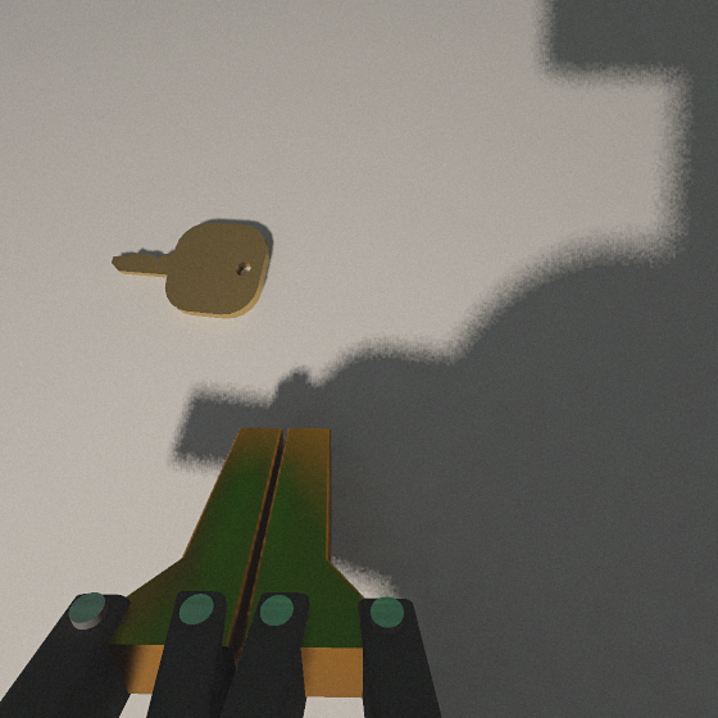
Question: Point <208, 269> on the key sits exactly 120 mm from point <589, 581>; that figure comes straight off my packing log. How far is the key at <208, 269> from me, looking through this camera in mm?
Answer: The depth is 139 mm.

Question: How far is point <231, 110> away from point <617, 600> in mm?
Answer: 169 mm

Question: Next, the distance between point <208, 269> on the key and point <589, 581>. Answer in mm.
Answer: You said it's 120 mm.

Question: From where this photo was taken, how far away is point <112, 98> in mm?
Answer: 169 mm.

